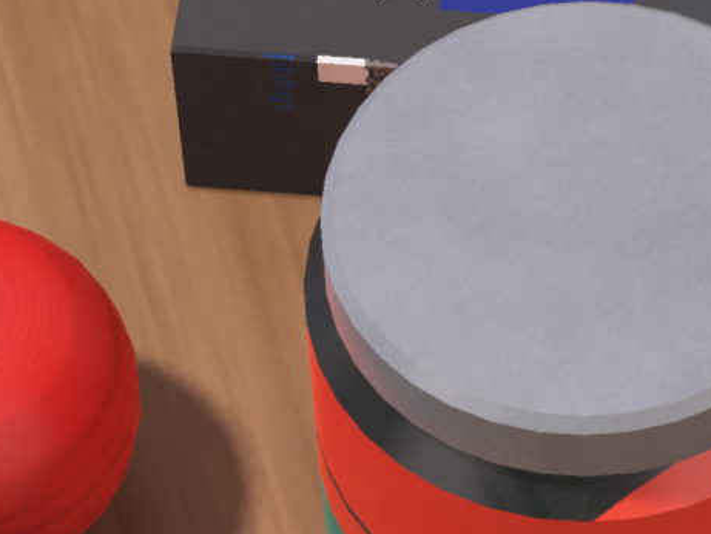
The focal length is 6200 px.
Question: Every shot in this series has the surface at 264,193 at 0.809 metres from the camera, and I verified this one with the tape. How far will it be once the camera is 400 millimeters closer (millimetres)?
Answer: 409 millimeters.

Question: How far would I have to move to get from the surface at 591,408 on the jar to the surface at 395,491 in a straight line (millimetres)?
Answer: 32 millimeters.

